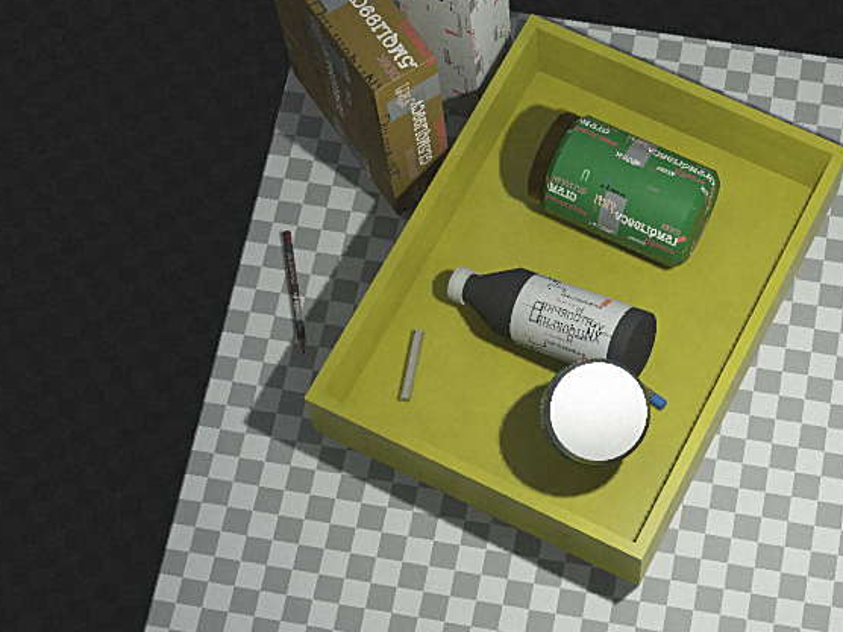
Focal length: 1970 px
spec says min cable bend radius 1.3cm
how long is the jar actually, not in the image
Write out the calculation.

Distance from the camera ~ 164.7 cm
Endpoints: (539, 150), (705, 224)
Size in pixels = sqrt((705 - 539)**2 + (224 - 150)**2) = 182 px
Actual size = distance from the camera * size in pixels / focal length = 164.7 * 182 / 1970 = 15.2 cm
